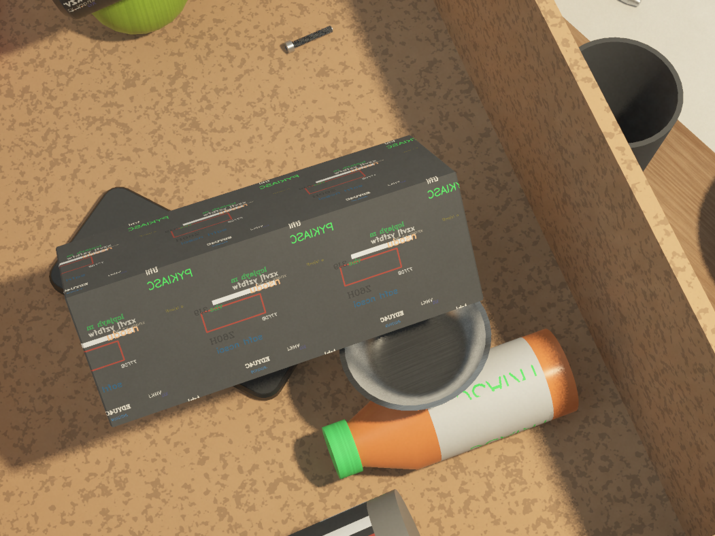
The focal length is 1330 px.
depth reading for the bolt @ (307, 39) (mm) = 858
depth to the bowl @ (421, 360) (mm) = 721
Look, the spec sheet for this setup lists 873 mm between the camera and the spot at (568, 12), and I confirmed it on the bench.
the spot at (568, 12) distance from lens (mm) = 873
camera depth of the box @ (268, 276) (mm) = 643
